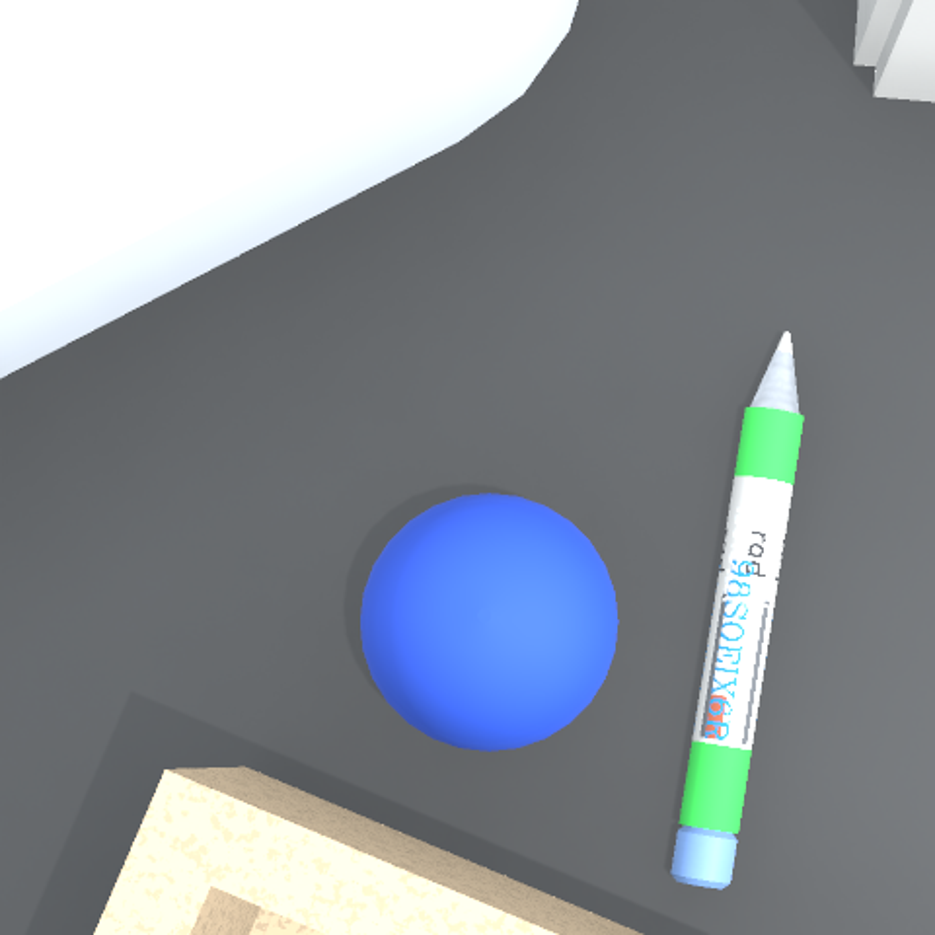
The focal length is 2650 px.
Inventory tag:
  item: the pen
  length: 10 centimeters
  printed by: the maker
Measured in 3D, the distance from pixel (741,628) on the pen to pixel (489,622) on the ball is 5 centimeters.
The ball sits 44 centimeters from the camera.
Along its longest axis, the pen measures 10 centimeters.
